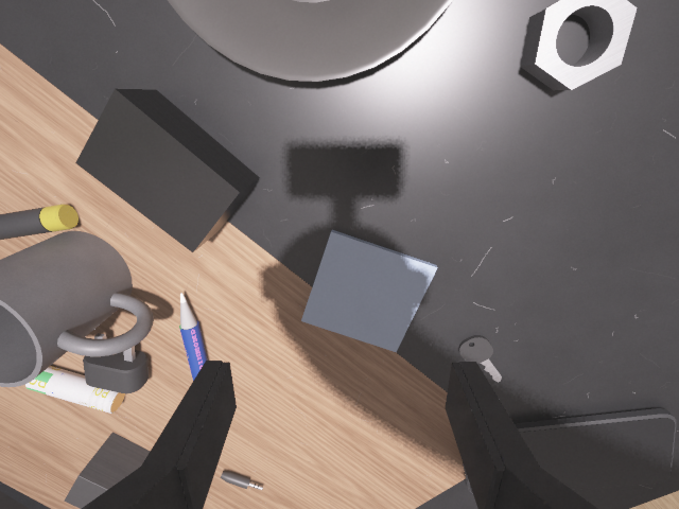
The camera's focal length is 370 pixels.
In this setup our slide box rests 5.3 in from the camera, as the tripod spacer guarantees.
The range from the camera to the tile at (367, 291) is 9.8 in.
